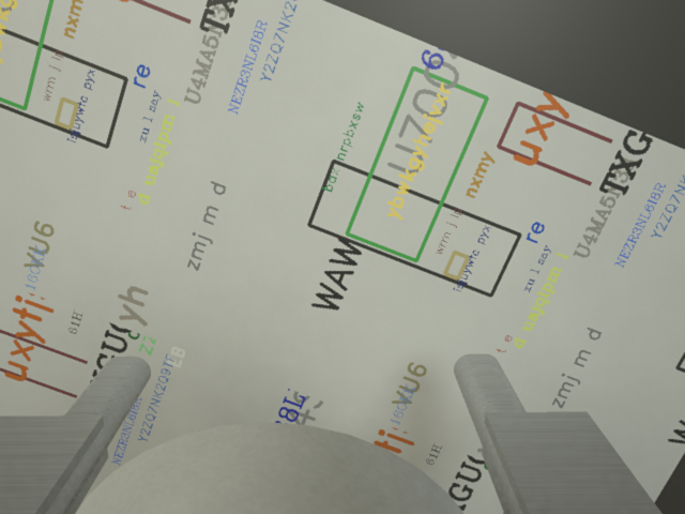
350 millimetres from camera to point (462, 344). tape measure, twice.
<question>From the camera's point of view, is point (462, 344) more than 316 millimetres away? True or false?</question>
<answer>true</answer>
